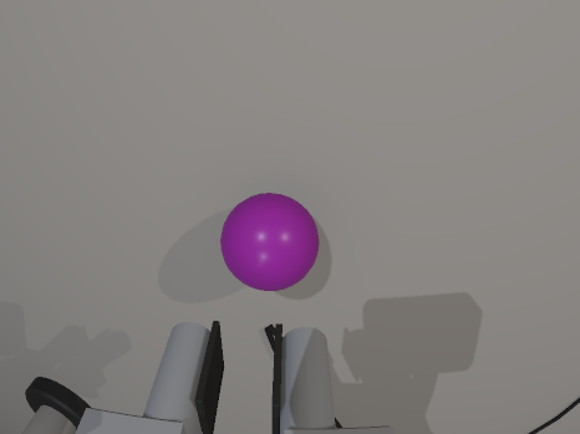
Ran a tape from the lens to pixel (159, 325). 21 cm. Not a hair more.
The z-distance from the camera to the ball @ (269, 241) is 13 cm.
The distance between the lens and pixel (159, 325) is 21 cm.
